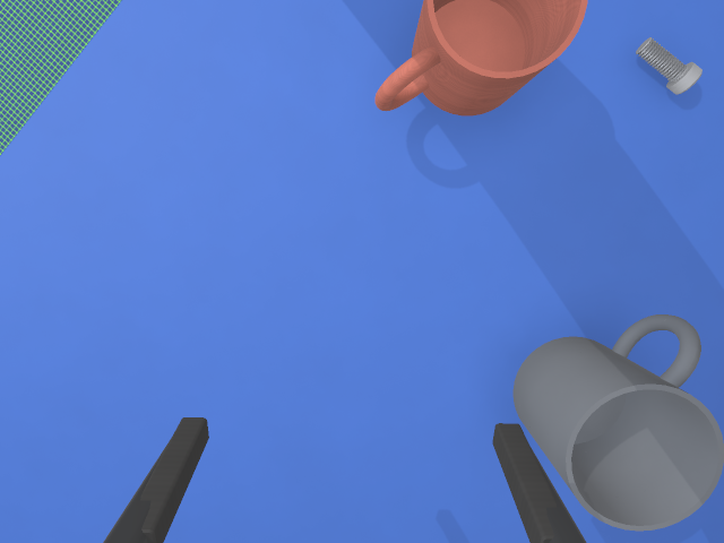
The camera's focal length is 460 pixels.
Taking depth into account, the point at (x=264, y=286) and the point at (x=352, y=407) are 11.1 cm apart.
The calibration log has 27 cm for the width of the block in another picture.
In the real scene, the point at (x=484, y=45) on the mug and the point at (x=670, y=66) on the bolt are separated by 11.8 cm, point to point.
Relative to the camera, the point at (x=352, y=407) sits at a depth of 34.2 cm.
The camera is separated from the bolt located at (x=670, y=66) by 29.4 cm.
